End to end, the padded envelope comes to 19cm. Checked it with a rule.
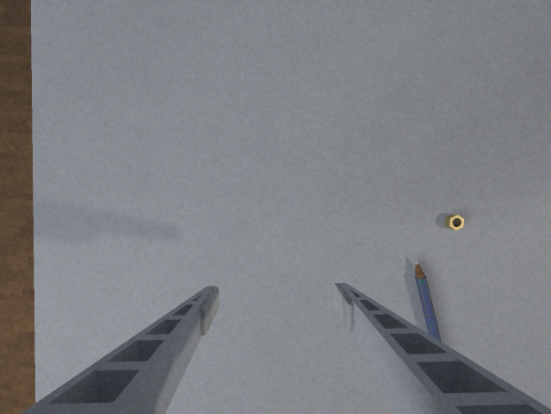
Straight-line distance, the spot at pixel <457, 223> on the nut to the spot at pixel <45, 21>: 42.8cm.
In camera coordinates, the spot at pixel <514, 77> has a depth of 20.9cm.
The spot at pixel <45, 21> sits 20.8cm from the camera.
